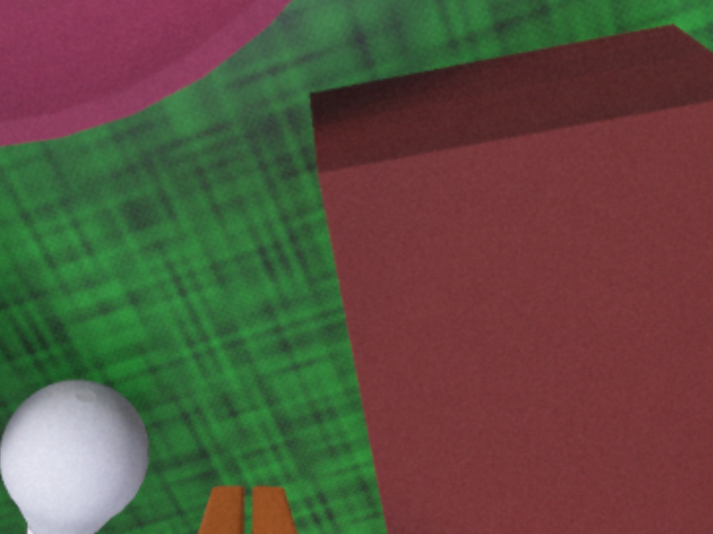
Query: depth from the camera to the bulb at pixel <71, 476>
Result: The scene depth at the bulb at pixel <71, 476> is 14.6 centimeters.
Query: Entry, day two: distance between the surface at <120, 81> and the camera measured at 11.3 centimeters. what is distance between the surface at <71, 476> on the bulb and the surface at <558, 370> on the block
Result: A string stretched from the surface at <71, 476> on the bulb to the surface at <558, 370> on the block would measure 7.3 centimeters.
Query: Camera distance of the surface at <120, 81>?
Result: Measured from the camera, the surface at <120, 81> is 11.3 centimeters away.
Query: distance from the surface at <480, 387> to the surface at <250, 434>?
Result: Measured in 3D, the distance from the surface at <480, 387> to the surface at <250, 434> is 5.4 centimeters.
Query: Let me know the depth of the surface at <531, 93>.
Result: The range from the camera to the surface at <531, 93> is 12.9 centimeters.
